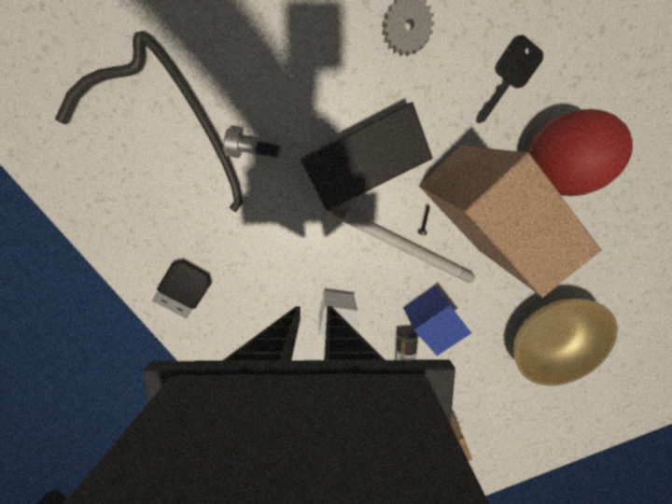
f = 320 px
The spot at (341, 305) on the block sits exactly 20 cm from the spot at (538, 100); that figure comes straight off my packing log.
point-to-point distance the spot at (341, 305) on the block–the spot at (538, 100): 20 cm
